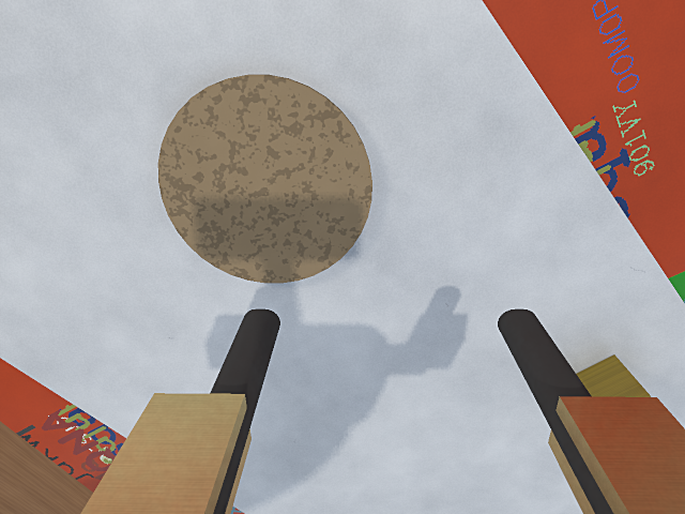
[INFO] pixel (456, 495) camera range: 11.3in
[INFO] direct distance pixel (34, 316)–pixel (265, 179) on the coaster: 5.9in
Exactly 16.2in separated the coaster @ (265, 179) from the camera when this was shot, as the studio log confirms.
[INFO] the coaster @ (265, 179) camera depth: 16.2in
